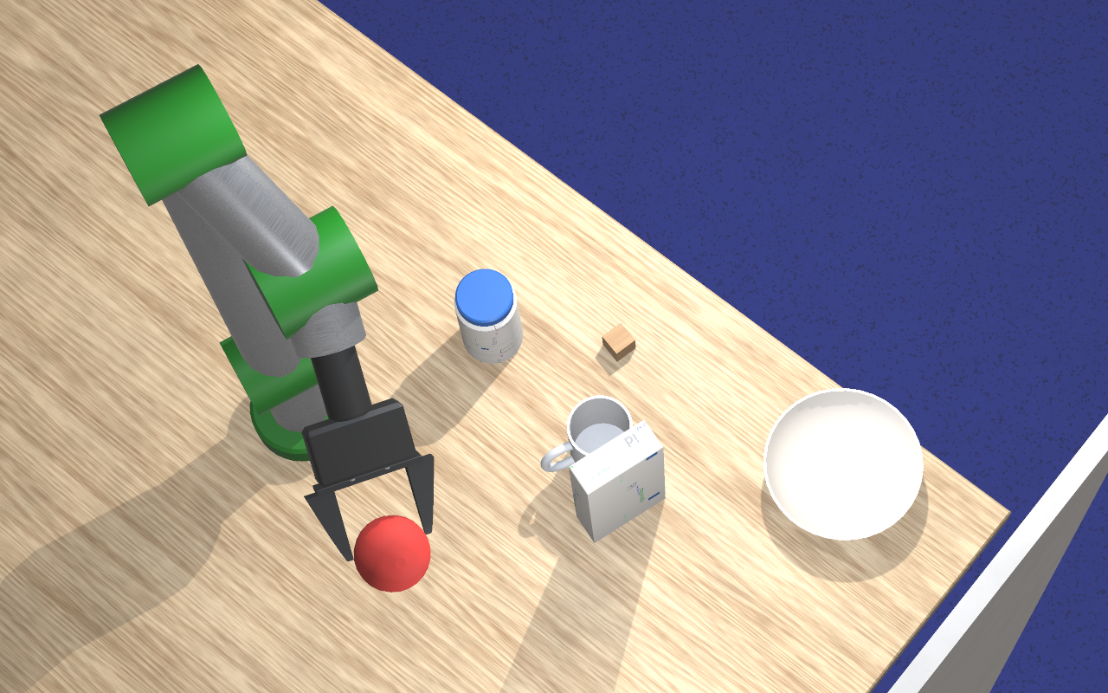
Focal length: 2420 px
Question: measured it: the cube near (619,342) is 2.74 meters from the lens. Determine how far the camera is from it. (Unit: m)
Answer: 2.74 meters

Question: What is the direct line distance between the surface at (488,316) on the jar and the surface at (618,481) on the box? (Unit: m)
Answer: roughly 0.25 meters

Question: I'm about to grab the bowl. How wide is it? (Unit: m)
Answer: roughly 0.17 meters

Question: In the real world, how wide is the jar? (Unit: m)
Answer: roughly 0.07 meters

